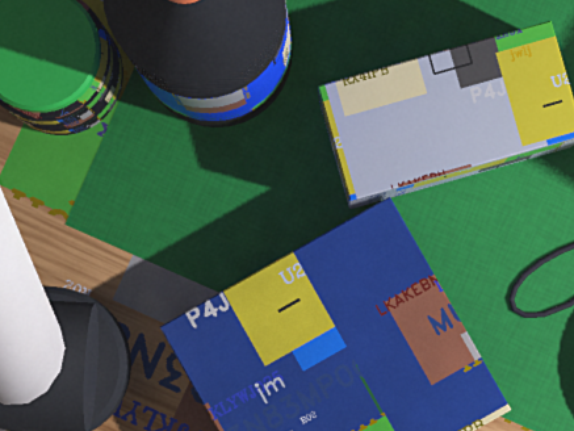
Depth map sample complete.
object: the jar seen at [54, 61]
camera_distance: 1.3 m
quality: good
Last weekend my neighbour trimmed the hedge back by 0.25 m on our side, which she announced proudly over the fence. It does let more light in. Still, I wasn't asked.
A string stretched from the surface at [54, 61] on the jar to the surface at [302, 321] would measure 0.2 m.
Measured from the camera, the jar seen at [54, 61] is 1.3 m away.
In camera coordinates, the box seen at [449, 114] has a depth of 1.34 m.
